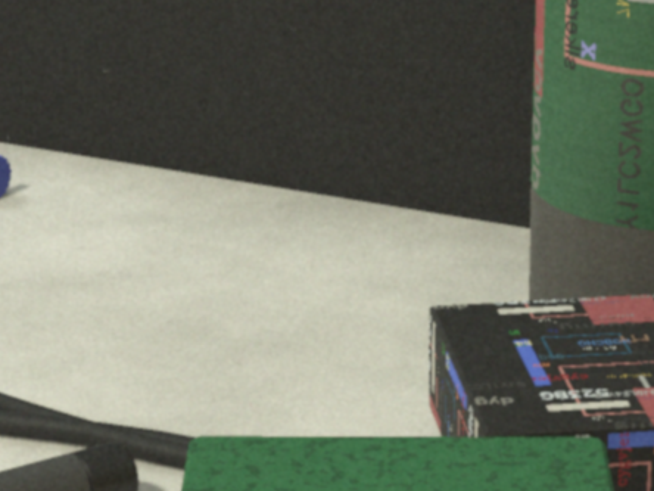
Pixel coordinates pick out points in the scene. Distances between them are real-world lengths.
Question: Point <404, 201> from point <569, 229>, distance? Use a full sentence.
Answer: Measured in 3D, the distance from point <404, 201> to point <569, 229> is 12.7 cm.

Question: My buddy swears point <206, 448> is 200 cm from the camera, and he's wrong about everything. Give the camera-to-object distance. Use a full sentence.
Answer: Seen from the camera, point <206, 448> lies at a depth of 54.8 cm.

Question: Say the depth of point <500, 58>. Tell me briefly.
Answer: The z-distance from the camera to point <500, 58> is 75.9 cm.

